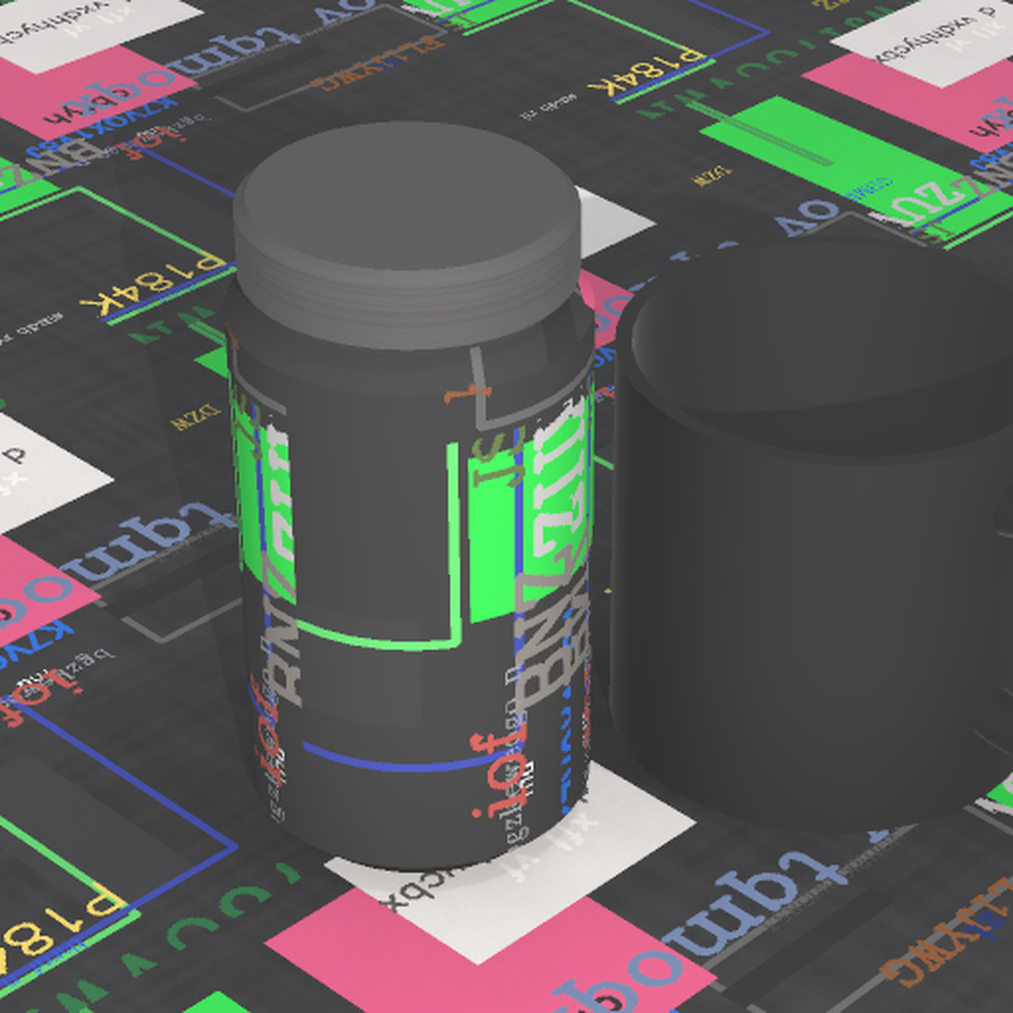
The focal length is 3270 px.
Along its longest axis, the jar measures 5.1 in.
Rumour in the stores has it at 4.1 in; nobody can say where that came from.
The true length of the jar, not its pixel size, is 5.1 in.
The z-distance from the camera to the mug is 22.1 in.
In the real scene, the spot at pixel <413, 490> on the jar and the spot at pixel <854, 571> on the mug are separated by 3.2 in, point to point.
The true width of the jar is 2.3 in.
